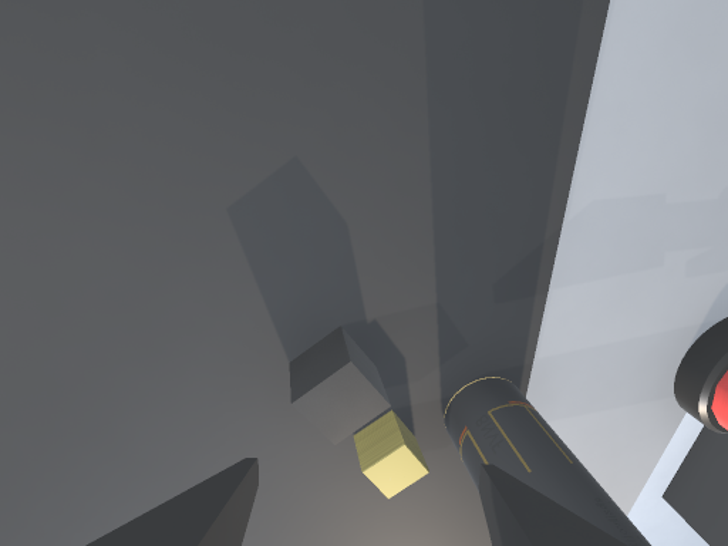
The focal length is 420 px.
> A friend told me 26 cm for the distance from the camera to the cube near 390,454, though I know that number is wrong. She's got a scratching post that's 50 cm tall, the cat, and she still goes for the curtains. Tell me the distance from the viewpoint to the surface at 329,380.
Approximately 20.2 cm.
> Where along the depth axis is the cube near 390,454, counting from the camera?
Roughly 23.5 cm.
